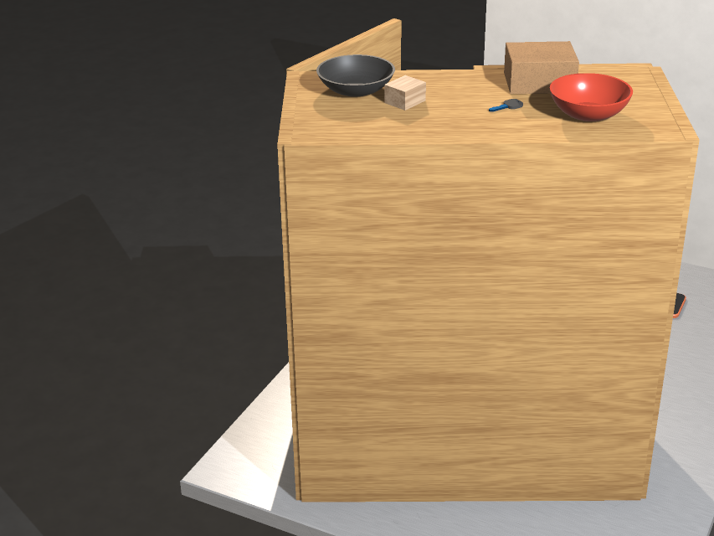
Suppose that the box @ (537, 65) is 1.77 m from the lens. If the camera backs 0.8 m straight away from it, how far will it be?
That would be 2.57 m.

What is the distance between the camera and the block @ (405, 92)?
That's 1.74 m.

